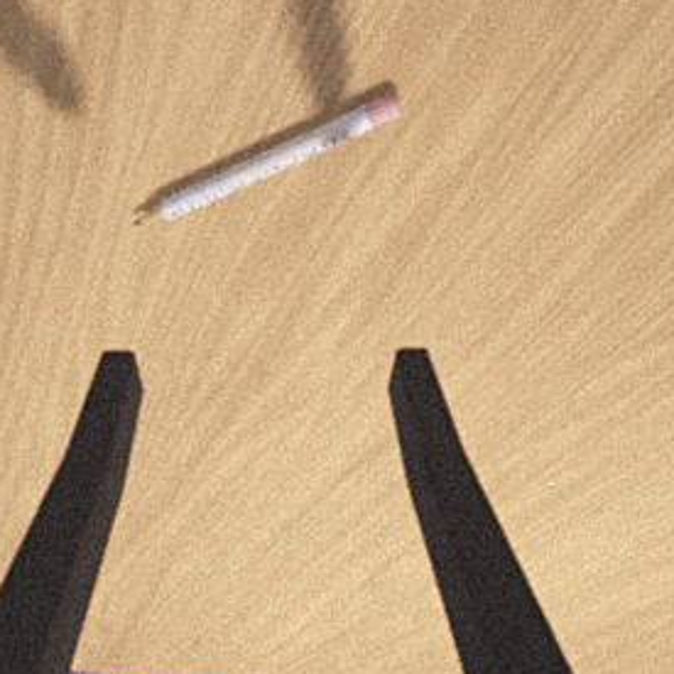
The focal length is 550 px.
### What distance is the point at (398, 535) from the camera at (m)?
Around 0.395 metres

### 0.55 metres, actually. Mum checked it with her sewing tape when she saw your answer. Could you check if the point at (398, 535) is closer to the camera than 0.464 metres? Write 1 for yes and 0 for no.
0

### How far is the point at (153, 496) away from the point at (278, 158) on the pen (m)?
Around 0.342 metres

